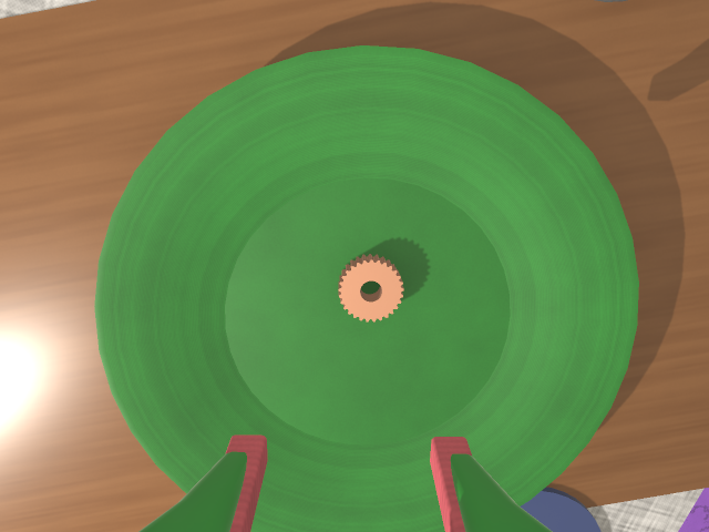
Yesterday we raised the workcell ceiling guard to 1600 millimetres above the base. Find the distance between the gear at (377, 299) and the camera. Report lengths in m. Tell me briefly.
The z-distance from the camera to the gear at (377, 299) is 0.211 m.
